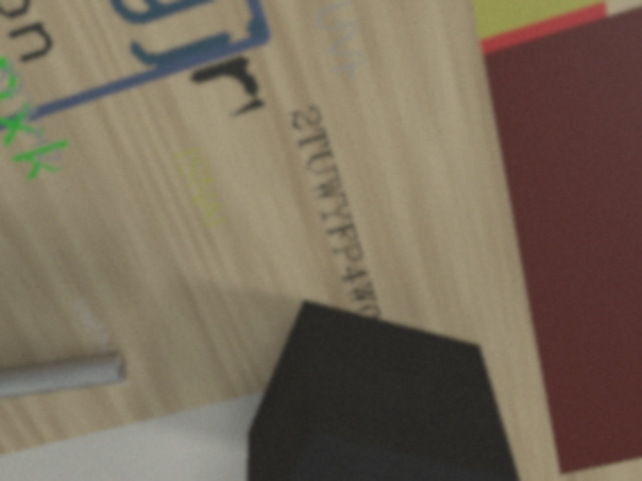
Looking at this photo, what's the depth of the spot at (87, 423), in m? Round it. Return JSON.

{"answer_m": 0.15}

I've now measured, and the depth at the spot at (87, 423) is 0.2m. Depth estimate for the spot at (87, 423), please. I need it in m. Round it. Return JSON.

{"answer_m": 0.2}

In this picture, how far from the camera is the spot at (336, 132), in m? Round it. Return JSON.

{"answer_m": 0.17}

